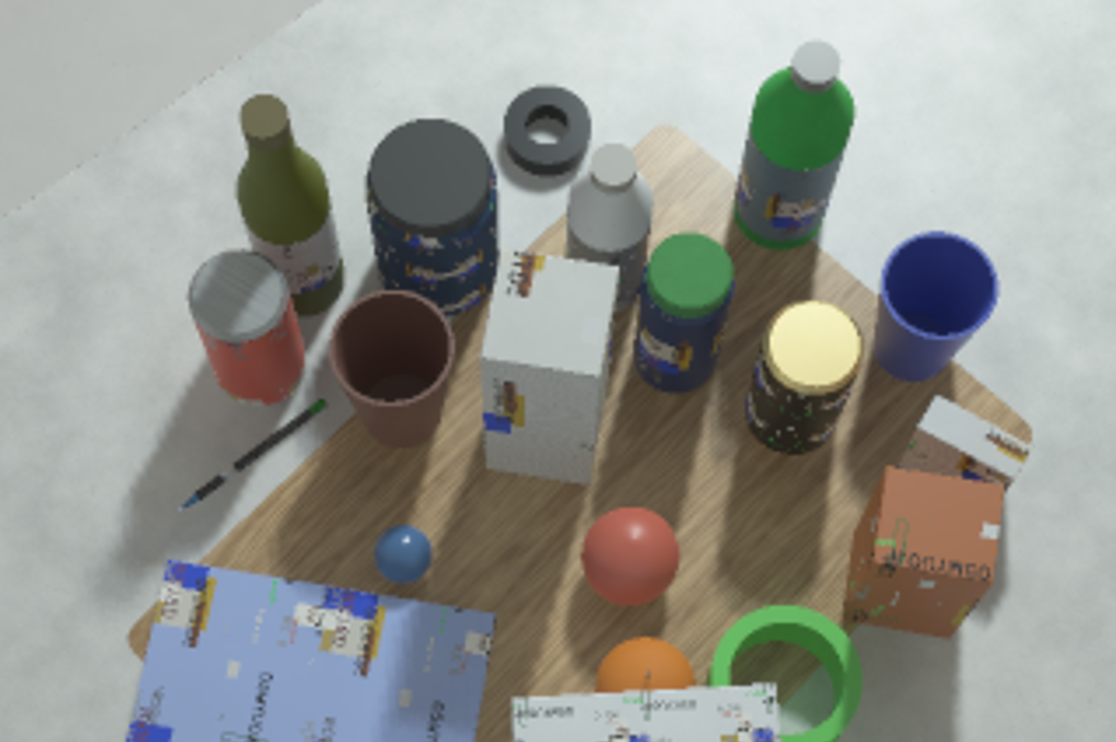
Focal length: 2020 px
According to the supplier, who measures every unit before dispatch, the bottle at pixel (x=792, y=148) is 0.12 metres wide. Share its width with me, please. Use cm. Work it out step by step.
Actual size = 12.0 cm (from the question)
There's nothing to calculate: the width is 12.0 cm.
